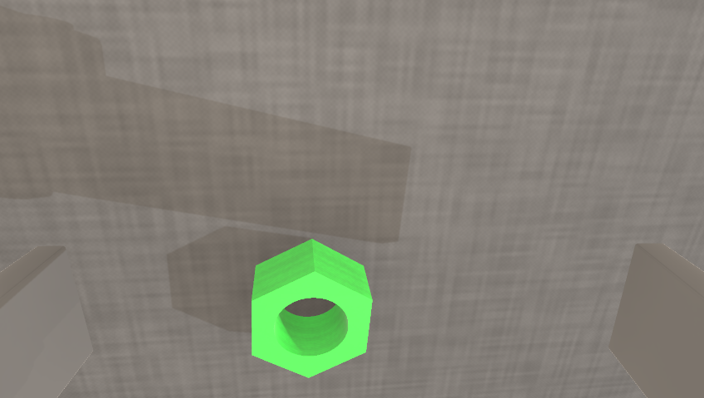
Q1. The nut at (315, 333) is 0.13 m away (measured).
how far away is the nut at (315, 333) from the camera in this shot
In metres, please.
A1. 0.13 m.

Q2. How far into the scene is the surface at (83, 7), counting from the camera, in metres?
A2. ~0.1 m.

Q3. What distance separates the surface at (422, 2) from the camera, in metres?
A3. ~0.1 m.

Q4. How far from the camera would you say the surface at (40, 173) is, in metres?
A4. ~0.11 m.

